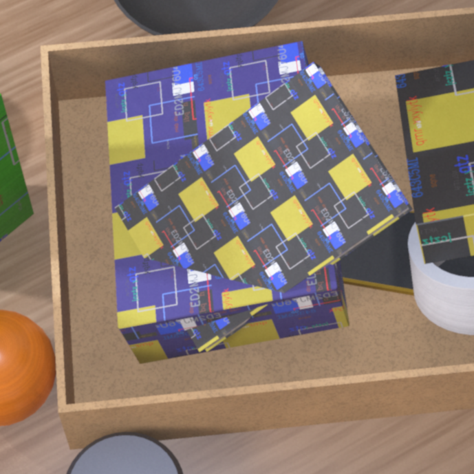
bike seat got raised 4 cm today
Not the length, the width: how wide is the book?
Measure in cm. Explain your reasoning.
Distance ≈ 109.7 cm
Edges: (175, 265), (364, 134)
Span in pixels = √((364 - 175)² + (265 - 134)²) = 230 px
Focal length ≈ 1580 px
Actual span = distance · span in pixels / focal length = 109.7 · 230 / 1580 = 16.0 cm
